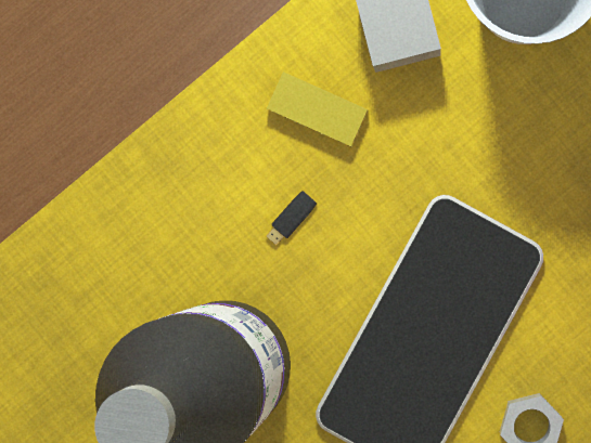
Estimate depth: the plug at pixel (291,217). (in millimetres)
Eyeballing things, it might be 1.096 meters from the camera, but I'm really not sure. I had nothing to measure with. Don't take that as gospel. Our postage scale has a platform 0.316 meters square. 991 mm.
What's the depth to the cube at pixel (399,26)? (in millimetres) 953 mm.
